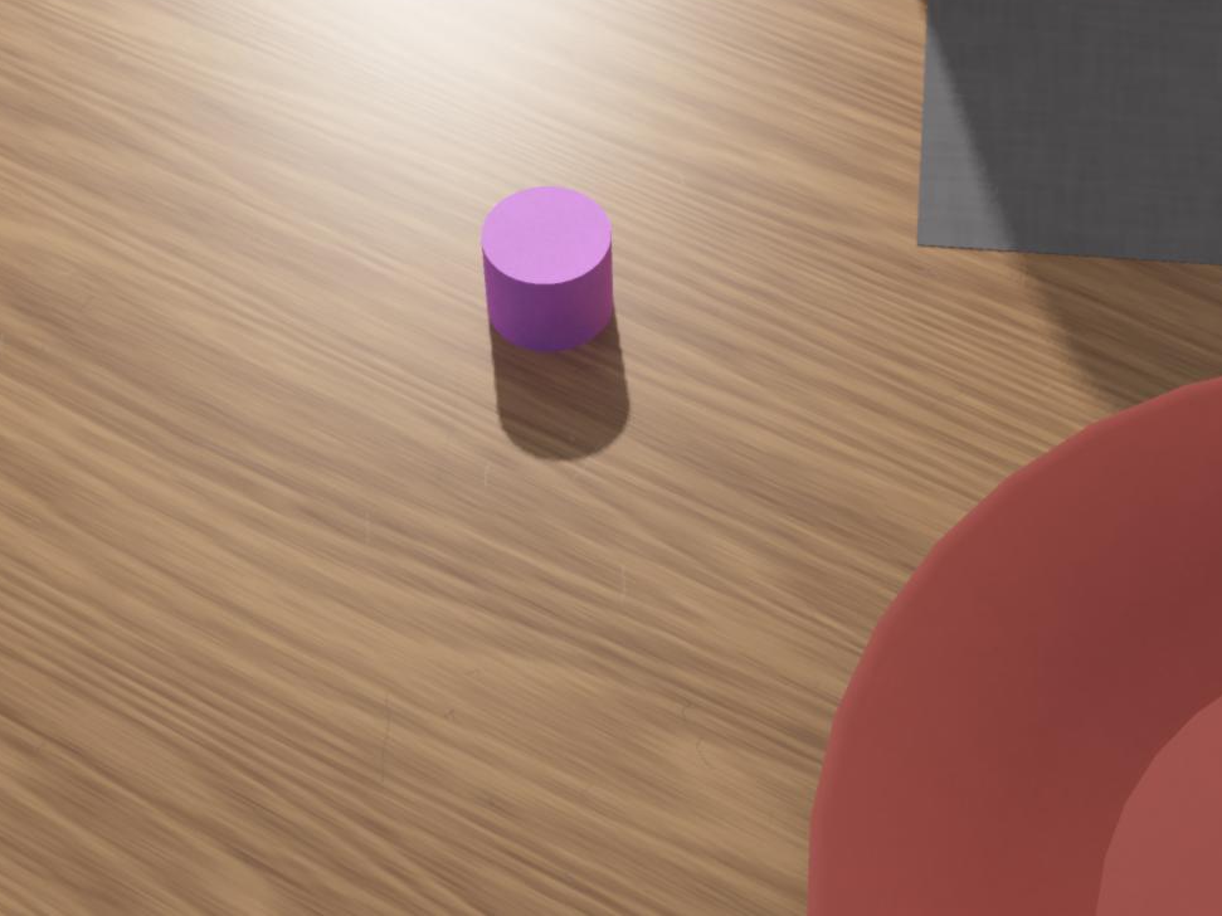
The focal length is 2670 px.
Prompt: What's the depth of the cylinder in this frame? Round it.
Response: 20 inches

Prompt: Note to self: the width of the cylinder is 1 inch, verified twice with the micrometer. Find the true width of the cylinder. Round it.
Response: 1 inch

